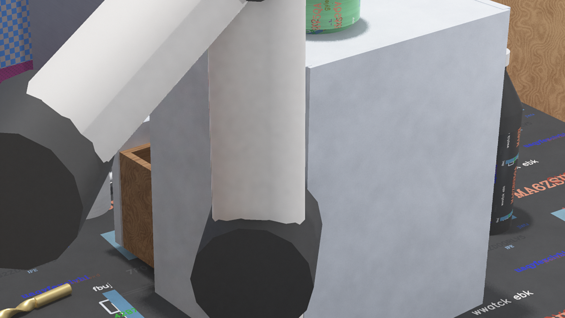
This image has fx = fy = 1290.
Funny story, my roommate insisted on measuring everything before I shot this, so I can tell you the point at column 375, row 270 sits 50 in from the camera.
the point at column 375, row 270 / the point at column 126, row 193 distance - 13.1 in
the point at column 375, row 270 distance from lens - 50 in
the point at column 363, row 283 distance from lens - 49.8 in
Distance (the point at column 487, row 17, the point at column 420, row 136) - 5.2 in
